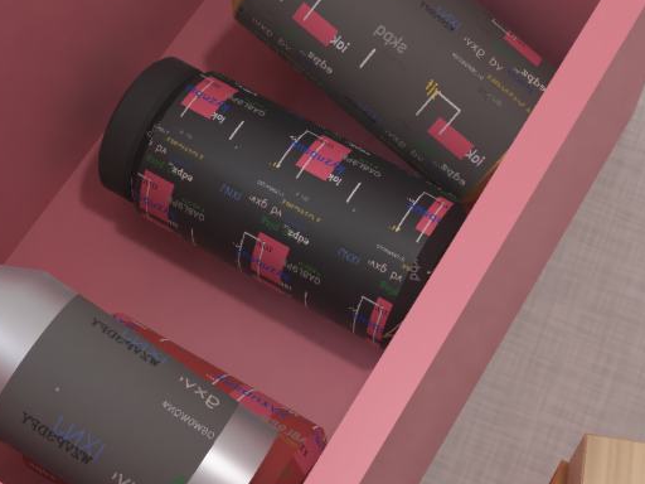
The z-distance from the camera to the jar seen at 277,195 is 510mm.
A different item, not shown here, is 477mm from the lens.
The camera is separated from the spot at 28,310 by 418mm.
